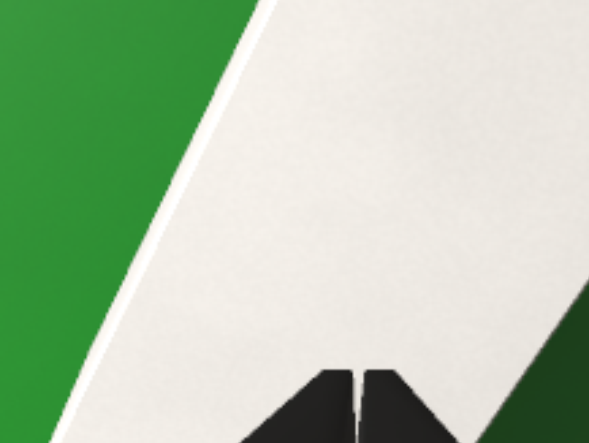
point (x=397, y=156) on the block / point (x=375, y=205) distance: 0.006 meters
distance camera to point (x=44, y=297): 0.19 meters
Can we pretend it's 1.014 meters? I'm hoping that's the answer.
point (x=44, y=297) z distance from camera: 0.19 meters
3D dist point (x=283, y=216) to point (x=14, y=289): 0.07 meters
